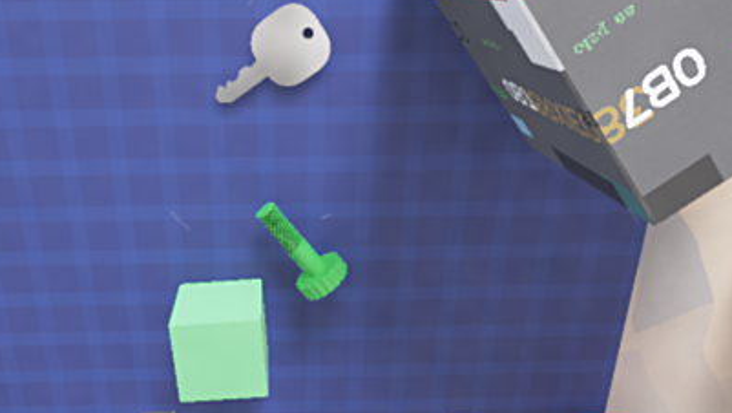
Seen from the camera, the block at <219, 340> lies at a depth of 21 centimeters.
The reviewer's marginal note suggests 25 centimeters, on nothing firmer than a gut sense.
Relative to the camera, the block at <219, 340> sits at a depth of 21 centimeters.
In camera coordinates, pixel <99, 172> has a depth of 22 centimeters.
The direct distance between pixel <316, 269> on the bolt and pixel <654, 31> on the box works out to 13 centimeters.
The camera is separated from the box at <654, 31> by 15 centimeters.
